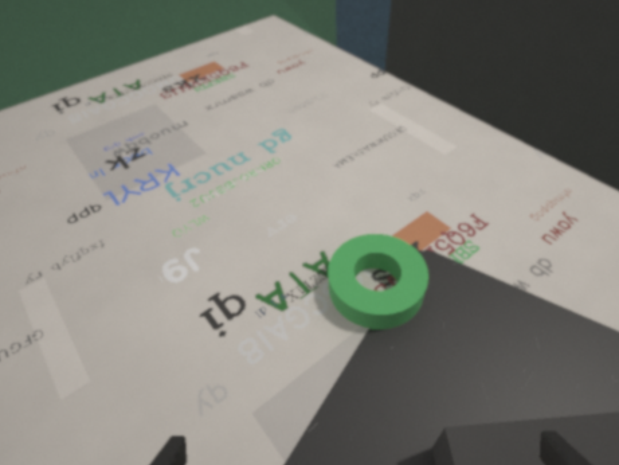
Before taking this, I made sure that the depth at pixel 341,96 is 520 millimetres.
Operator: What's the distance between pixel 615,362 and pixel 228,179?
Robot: I get 358 millimetres.
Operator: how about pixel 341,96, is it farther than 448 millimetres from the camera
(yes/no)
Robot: yes
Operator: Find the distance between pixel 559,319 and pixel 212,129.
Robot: Straight line: 396 millimetres.
